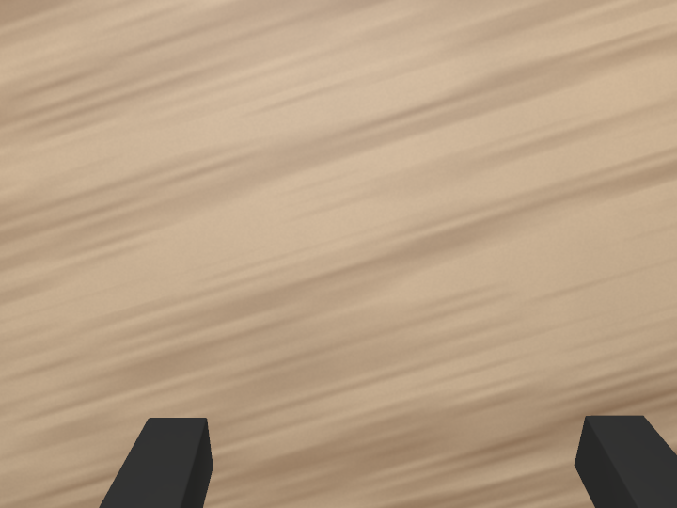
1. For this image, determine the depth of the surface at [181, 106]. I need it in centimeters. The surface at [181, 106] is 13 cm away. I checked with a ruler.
Seen from the camera, the surface at [181, 106] lies at a depth of 13 cm.
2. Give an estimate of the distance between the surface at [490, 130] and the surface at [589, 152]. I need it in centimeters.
In the real scene, the surface at [490, 130] and the surface at [589, 152] are separated by 2.3 cm, point to point.
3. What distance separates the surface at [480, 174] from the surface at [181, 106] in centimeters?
The straight-line distance between the surface at [480, 174] and the surface at [181, 106] is 7 cm.
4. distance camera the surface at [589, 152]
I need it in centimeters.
Along the camera's viewing axis, the surface at [589, 152] is 12.9 cm out.
